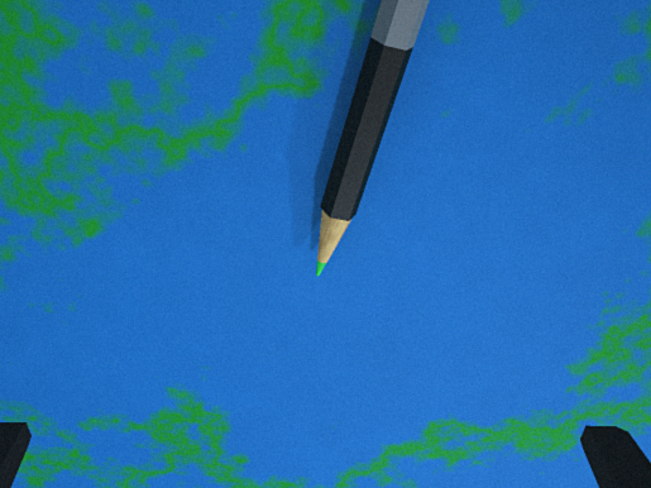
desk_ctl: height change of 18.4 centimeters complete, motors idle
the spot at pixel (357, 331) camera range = 17.3 centimeters
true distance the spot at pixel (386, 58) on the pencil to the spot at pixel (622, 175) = 7.1 centimeters
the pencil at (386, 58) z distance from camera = 11.7 centimeters
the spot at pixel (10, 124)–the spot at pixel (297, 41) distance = 6.8 centimeters
